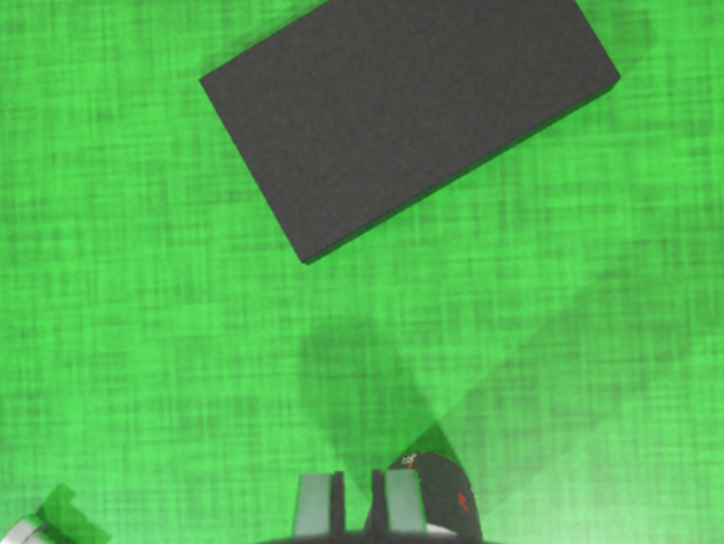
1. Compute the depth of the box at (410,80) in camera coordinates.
368 mm from the camera.
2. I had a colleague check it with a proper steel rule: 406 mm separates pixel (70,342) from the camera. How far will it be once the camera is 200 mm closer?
Going by the figure you gave, it's 206 mm.
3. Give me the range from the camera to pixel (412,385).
386 mm from the camera.
